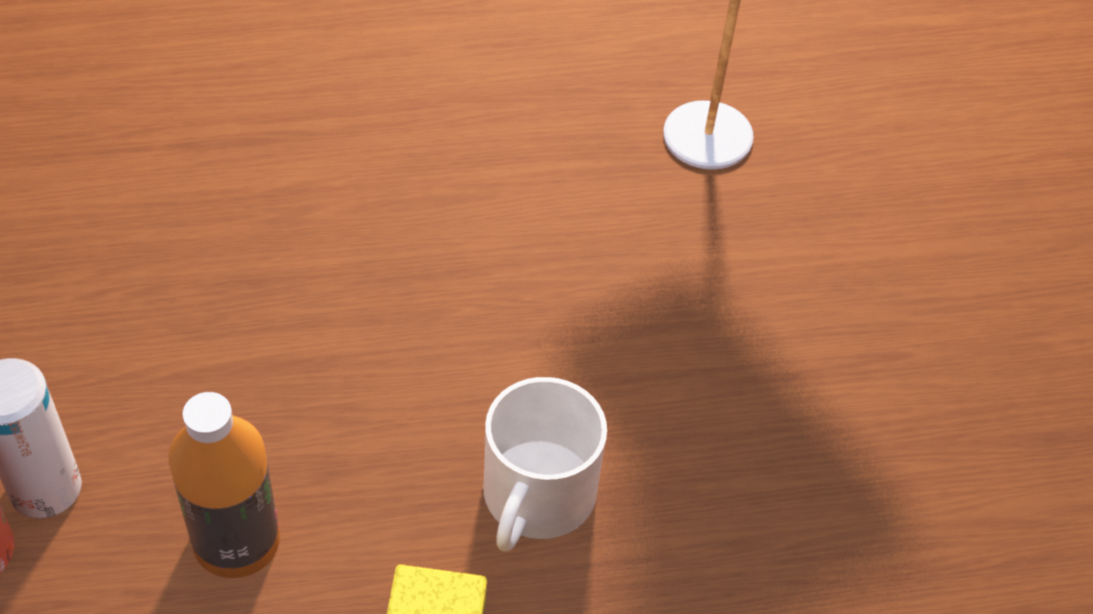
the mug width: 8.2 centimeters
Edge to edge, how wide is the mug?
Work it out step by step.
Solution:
Actual size ≈ 8.2 cm, as given
There's nothing to calculate: the width is 8.2 cm.
